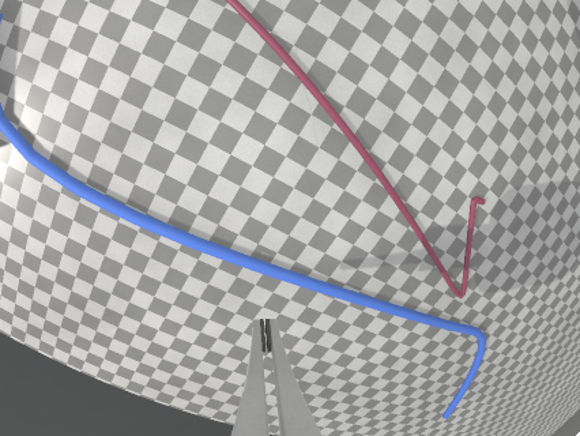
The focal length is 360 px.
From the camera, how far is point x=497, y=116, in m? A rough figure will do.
0.16 meters
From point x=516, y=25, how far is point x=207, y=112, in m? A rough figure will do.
0.16 meters
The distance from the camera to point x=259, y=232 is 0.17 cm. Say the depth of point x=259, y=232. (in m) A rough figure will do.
I think there's been a mix-up: it looks like 0.17 meters, not 0.17 cm.
